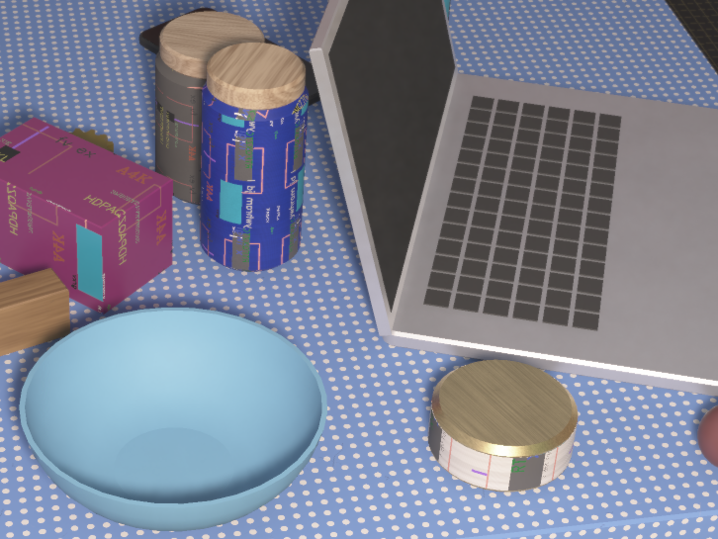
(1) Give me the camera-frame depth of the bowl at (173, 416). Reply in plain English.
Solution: The scene depth at the bowl at (173, 416) is 110.7cm.
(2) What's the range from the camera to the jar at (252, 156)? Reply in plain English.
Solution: The distance from the camera to the jar at (252, 156) is 117.5cm.
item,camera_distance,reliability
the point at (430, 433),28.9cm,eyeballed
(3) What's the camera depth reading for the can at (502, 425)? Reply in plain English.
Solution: The range from the camera to the can at (502, 425) is 107.4cm.
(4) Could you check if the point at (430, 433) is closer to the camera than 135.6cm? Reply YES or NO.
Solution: YES.
